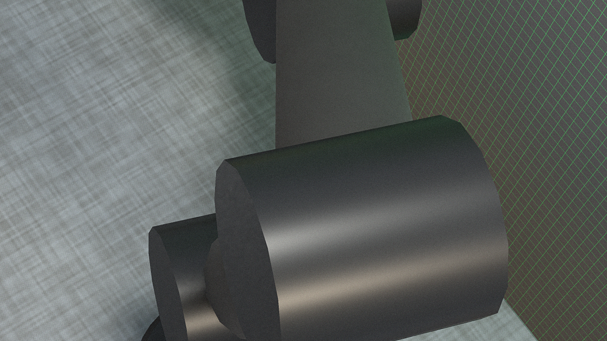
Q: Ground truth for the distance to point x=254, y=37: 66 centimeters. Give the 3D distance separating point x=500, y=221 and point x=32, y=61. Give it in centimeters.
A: 43.2 centimeters.
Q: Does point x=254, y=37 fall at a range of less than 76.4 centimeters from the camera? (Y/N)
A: Y.
